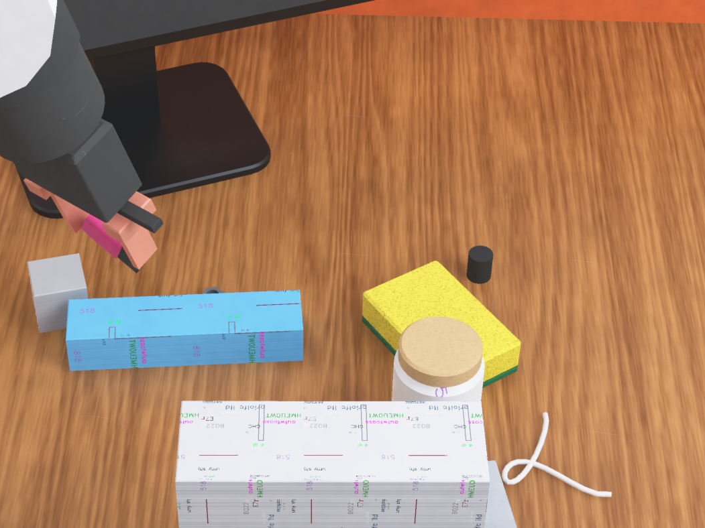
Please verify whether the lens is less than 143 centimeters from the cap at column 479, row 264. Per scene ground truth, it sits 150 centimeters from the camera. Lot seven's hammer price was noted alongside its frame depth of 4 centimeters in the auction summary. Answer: no
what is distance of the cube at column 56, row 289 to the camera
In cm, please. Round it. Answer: 143 centimeters
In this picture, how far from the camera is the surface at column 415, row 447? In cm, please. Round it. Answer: 105 centimeters
